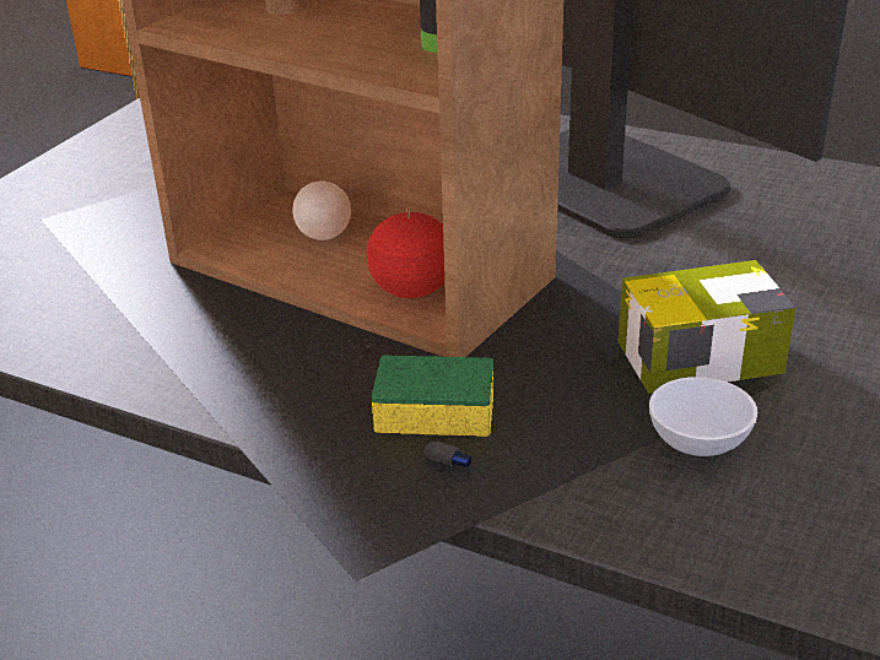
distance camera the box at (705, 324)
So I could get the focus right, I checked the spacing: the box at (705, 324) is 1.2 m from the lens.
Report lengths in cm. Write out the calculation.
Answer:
Distance ≈ 120.0 cm (your figure)
There's nothing to calculate: the depth is 120.0 cm.
